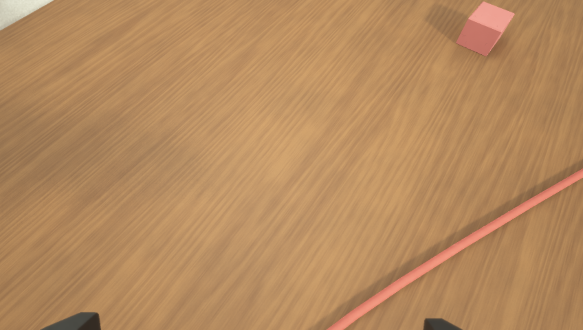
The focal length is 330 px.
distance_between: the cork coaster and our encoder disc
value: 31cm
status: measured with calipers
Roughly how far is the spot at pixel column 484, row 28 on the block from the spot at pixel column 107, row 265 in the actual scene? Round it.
38cm.
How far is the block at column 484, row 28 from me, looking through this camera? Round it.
31cm.
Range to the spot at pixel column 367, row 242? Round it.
23cm.
